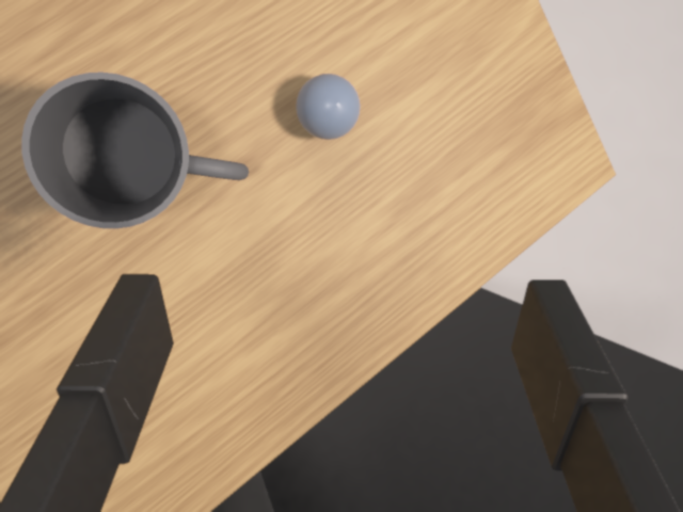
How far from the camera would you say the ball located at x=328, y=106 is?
~34.3 centimeters

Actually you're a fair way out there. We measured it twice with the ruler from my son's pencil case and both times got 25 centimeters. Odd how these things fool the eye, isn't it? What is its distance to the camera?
25 centimeters

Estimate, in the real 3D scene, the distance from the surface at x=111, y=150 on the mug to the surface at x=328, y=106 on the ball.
~10.1 centimeters

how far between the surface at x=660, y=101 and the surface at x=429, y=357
~63.8 centimeters

